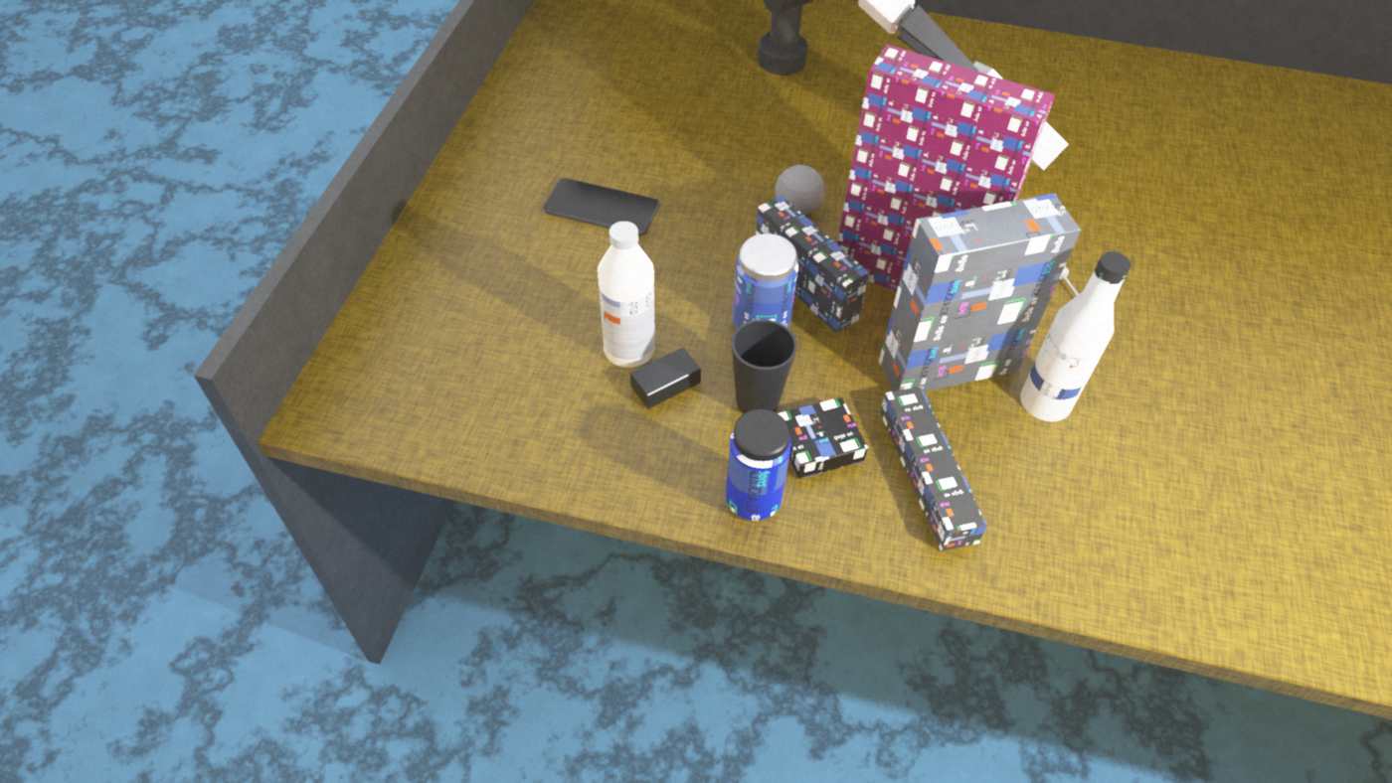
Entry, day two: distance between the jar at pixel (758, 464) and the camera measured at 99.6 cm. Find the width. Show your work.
Depth = 99.6 cm (given)
Endpoints: (728, 462), (786, 467)
Span in pixels = sqrt((786 - 728)^2 + (467 - 462)^2) = 58 px
Focal length ≈ 1000 px
True span = depth * span in pixels / focal length = 99.6 * 58 / 1000 = 5.8 cm
